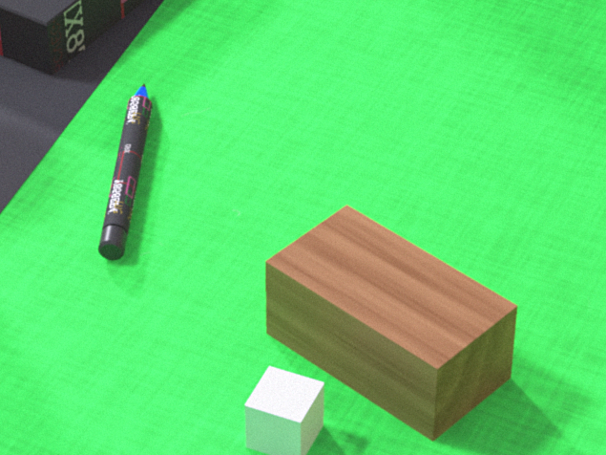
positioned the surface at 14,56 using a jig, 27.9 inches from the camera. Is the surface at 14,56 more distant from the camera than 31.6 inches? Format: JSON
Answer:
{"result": false}
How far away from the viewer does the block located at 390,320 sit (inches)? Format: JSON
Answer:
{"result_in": 22.5}
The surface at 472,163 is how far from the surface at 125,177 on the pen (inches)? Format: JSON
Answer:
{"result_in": 4.4}
